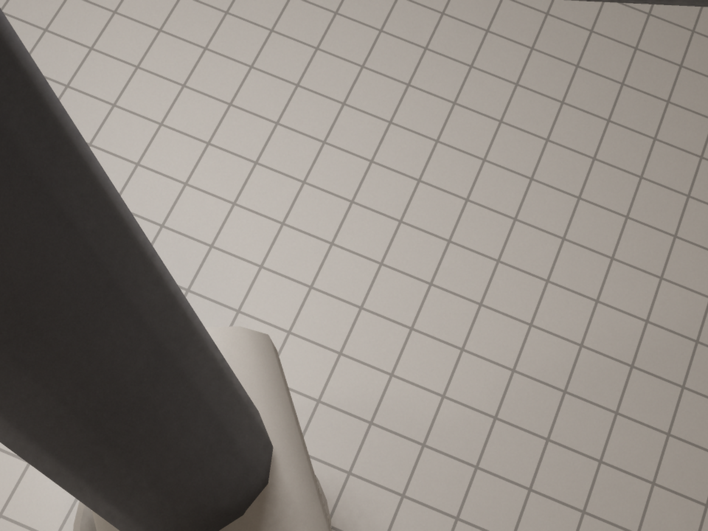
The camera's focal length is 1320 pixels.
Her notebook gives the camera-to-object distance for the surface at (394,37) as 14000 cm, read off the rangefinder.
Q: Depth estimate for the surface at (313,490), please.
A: 61.6 cm.
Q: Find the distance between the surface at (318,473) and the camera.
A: 77.2 cm.
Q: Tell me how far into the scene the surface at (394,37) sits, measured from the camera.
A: 14000 cm can't be right. It looks like about 92.1 cm.
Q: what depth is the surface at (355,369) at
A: 80.4 cm.
